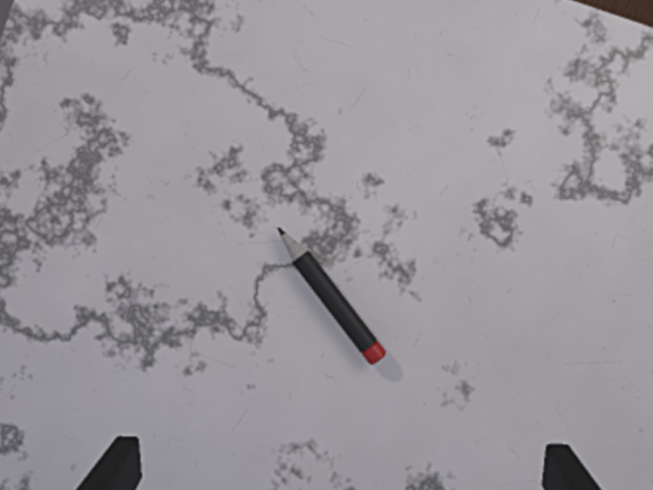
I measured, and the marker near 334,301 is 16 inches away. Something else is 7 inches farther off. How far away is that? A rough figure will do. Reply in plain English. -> That would be 23 inches.
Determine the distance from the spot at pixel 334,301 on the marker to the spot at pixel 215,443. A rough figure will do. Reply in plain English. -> 5 inches
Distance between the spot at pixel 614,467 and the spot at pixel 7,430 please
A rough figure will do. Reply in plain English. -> 17 inches
